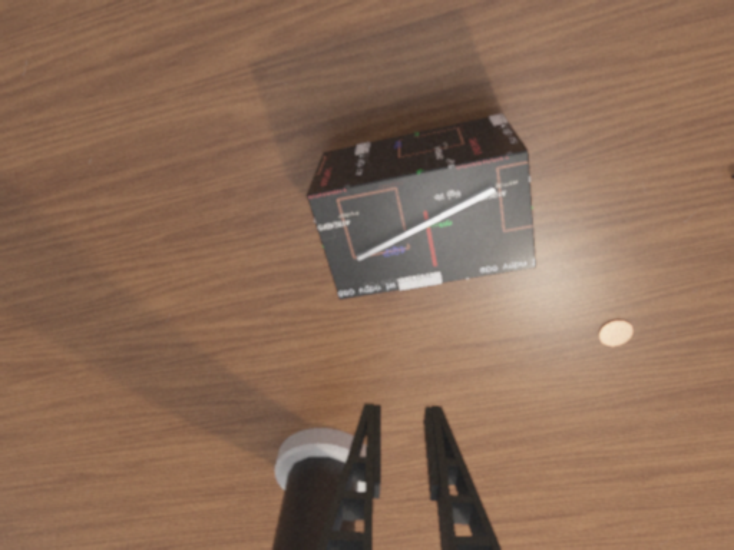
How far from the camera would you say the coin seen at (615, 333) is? 37.5 centimeters
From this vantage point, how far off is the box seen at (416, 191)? 25.2 centimeters
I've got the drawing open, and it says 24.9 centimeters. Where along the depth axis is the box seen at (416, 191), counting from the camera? 24.9 centimeters
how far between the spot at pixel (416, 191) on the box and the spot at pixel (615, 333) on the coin 21.8 centimeters
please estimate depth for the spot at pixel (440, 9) 26.7 centimeters
